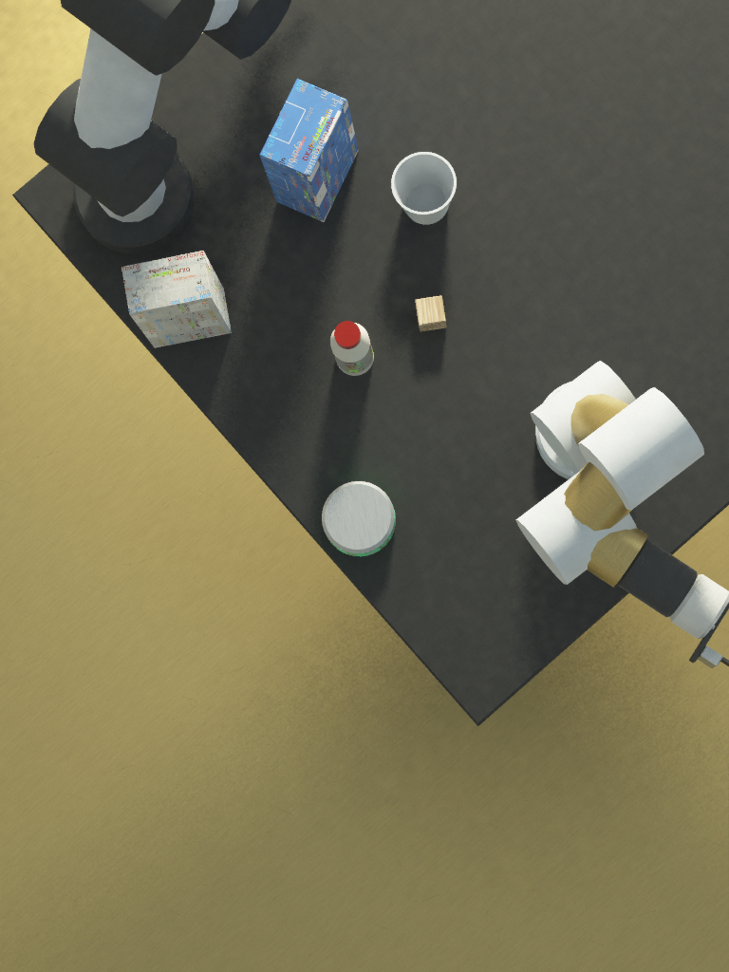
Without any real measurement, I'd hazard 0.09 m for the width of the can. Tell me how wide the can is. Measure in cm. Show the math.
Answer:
Distance from the camera ≈ 232.1 cm
Edge pixels: (322, 518), (395, 518)
Size in the image = 395 - 322 = 73 px
Focal length ≈ 2000 px
Physical size = distance from the camera * size in the image / focal length = 232.1 * 73 / 2000 = 8.5 cm
